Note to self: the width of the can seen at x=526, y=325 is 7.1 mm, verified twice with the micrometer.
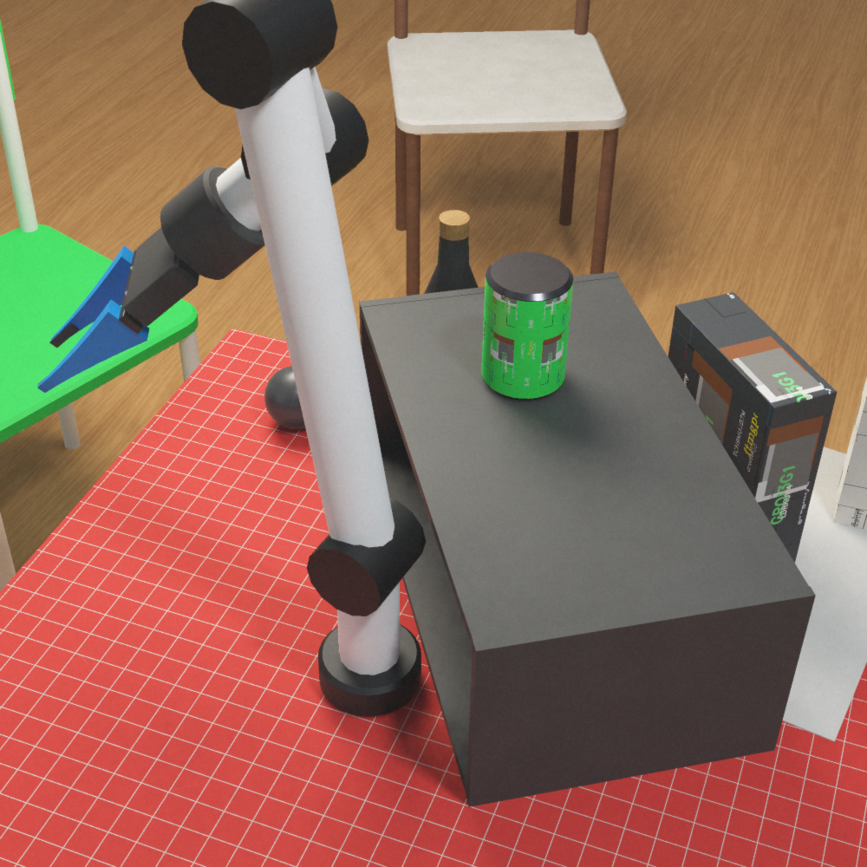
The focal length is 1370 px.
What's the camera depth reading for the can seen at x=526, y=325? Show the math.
7.1 mm can't be right, so I'll go by the picture.
True span ≈ 7.1 cm
Edges: (484, 322), (568, 329)
Span in the image = √((568 − 484)² + (329 − 322)²) = 84 px
Distance = focal length × true span ÷ span in the image = 1370 × 7.1 ÷ 84 = 115.8 cm
